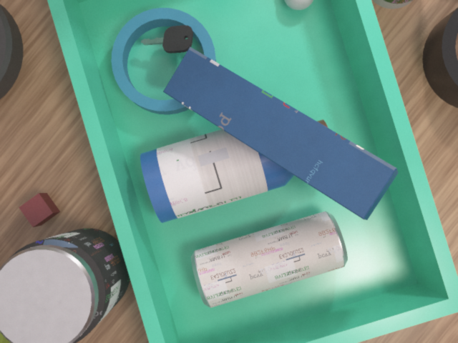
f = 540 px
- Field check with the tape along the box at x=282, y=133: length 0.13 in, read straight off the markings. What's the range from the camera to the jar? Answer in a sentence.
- It's roughly 15.3 in from the lens.
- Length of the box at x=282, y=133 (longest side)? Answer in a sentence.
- 0.13 in can't be right. It looks like about 7.7 in.
